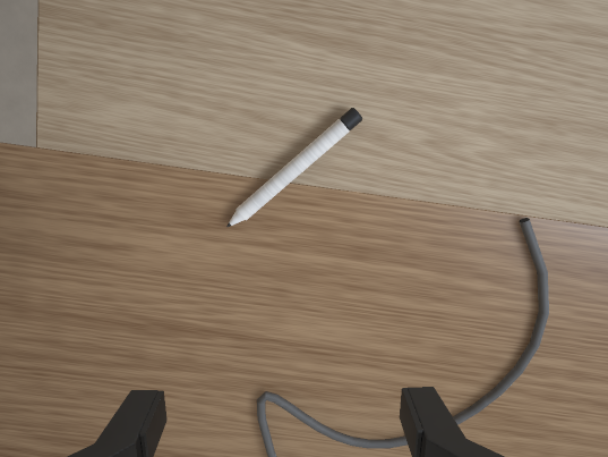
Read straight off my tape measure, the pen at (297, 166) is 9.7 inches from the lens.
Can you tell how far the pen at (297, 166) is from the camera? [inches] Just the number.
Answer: 9.7
